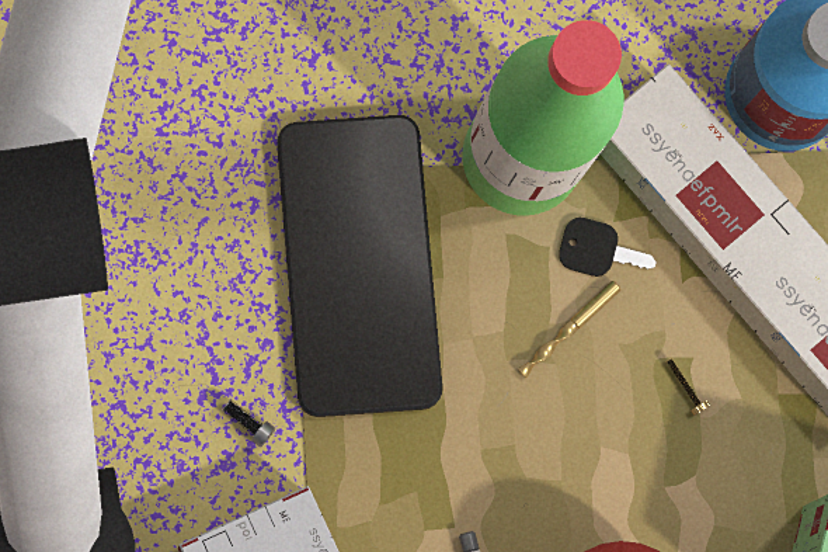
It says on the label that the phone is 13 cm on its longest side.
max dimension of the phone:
13 cm.
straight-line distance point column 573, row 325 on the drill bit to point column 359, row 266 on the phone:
10 cm.
